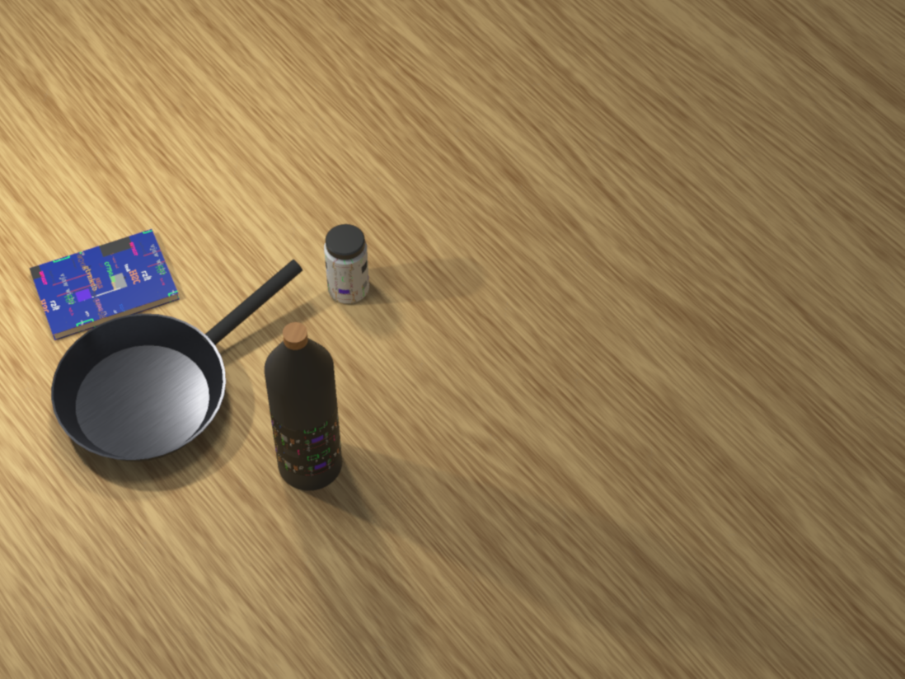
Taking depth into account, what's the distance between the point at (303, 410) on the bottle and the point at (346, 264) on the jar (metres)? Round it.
0.3 m

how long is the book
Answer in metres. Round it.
0.2 m

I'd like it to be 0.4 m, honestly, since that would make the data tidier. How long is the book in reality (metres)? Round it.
0.2 m

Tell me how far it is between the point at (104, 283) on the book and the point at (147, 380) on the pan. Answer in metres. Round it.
0.2 m

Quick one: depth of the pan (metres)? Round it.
2.5 m

